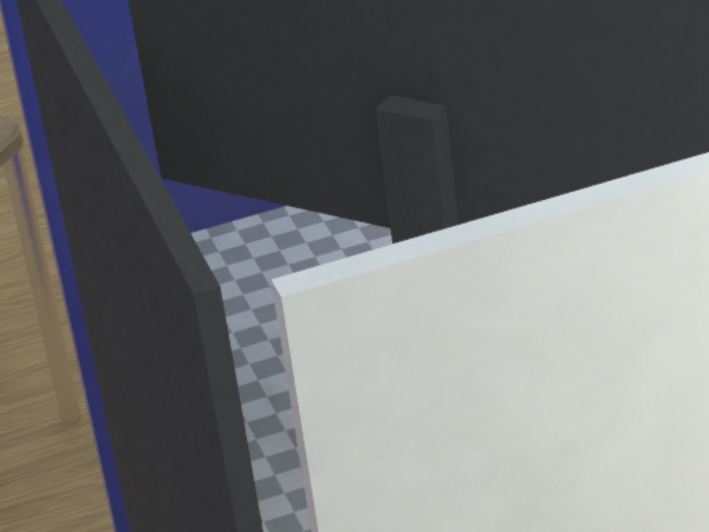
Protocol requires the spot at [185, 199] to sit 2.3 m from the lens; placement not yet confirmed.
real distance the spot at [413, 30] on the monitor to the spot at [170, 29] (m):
0.26
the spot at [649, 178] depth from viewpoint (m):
1.51
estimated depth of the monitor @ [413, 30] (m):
2.08
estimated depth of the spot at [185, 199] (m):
2.64
